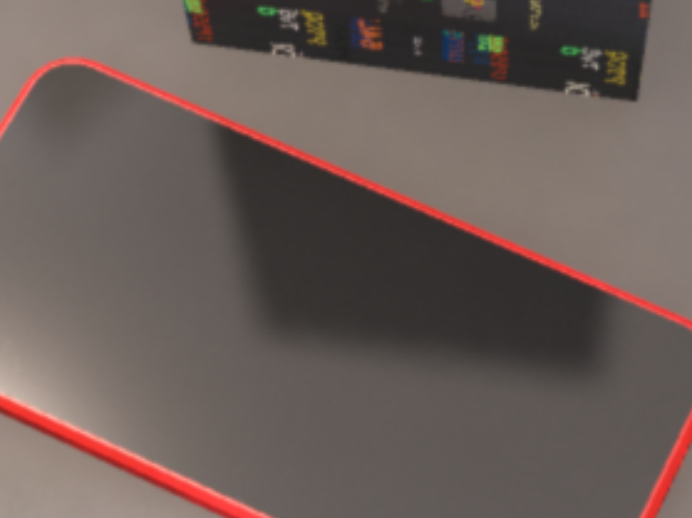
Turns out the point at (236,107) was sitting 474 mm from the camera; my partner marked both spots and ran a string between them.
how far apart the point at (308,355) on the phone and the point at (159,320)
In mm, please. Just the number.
30
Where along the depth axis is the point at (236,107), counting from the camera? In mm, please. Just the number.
474
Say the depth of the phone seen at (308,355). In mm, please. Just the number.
441
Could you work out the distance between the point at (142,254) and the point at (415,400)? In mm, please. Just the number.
62
